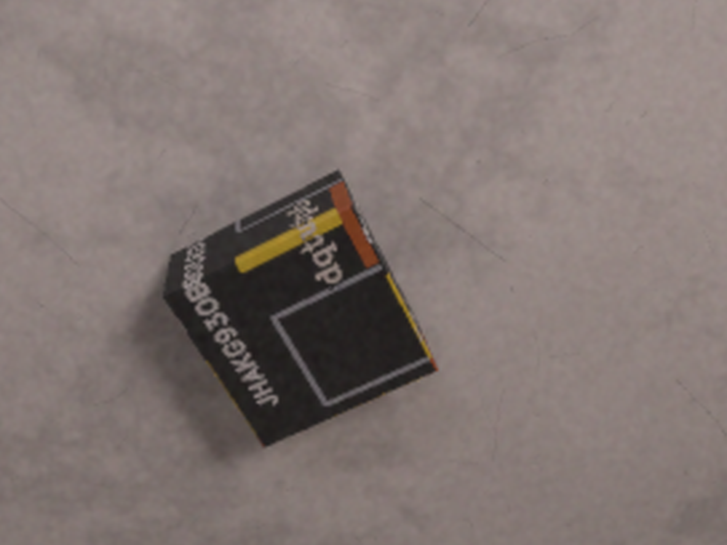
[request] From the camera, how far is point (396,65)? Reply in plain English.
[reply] About 9.3 inches from the camera.
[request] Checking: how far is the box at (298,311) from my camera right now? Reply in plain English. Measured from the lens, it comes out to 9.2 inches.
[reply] It's 9.2 inches away.
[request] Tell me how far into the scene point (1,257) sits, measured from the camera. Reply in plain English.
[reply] The camera is 9.6 inches from point (1,257).
